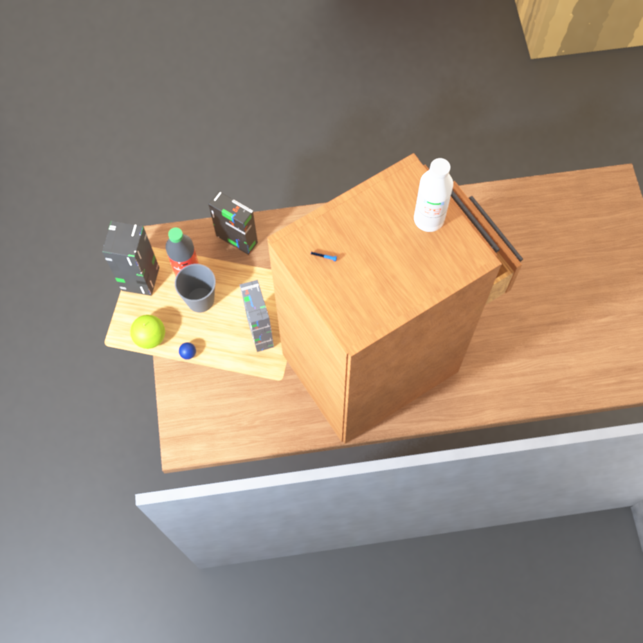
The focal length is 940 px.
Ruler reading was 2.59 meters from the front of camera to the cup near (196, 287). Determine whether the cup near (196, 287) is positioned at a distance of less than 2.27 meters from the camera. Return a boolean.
false
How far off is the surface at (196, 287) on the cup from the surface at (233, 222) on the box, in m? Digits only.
0.22
